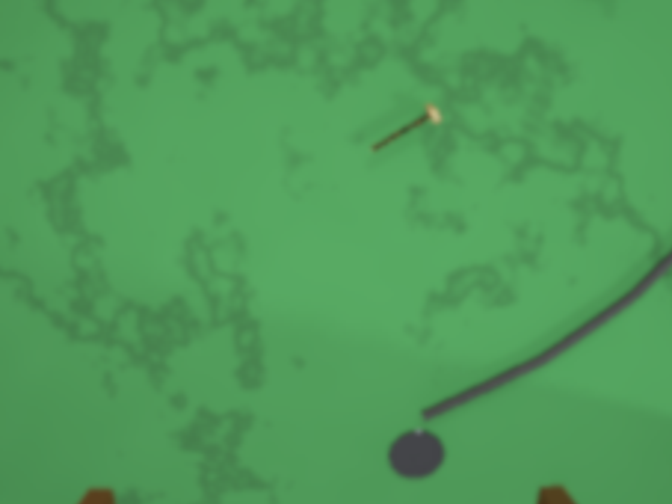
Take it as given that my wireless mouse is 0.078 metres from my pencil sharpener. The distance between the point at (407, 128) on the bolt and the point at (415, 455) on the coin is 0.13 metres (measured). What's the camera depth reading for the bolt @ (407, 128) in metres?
The camera is 0.219 metres from the bolt @ (407, 128).

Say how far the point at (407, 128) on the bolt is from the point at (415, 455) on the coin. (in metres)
It comes to 0.13 metres.

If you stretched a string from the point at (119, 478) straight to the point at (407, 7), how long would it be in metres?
0.223 metres

